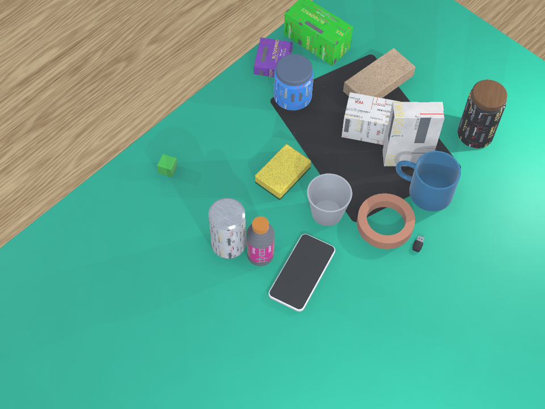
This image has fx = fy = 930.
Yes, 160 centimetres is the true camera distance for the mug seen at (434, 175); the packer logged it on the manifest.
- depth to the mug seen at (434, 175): 160 centimetres.
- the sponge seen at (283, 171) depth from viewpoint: 158 centimetres.
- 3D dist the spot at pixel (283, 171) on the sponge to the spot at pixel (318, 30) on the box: 29 centimetres.
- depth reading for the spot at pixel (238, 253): 151 centimetres.
